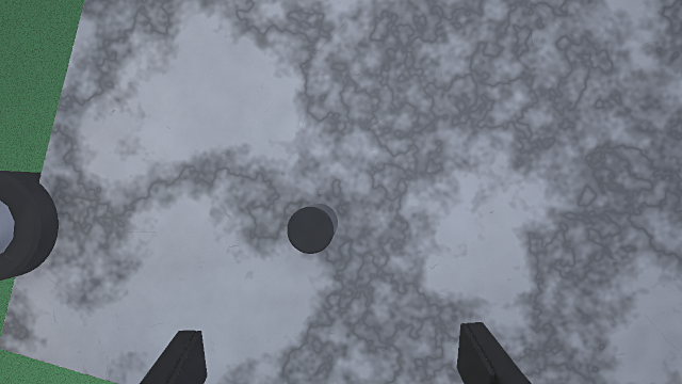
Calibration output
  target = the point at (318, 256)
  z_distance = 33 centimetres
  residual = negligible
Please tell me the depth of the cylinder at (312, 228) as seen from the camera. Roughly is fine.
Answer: Approximately 27 centimetres.
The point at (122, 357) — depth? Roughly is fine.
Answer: Approximately 34 centimetres.
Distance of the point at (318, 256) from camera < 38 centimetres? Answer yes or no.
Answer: Yes.
